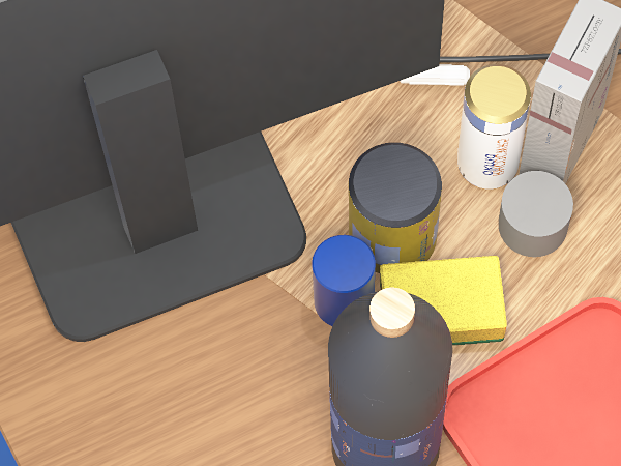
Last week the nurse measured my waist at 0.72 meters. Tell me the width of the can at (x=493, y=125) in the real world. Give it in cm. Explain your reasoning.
Distance from the camera ~ 163.4 cm
Edges: (461, 122), (523, 131)
Apparent size = sqrt((523 - 461)**2 + (131 - 122)**2) = 63 px
Focal length ~ 2030 px
Real size = distance from the camera * apparent size / focal length = 163.4 * 63 / 2030 = 5.1 cm
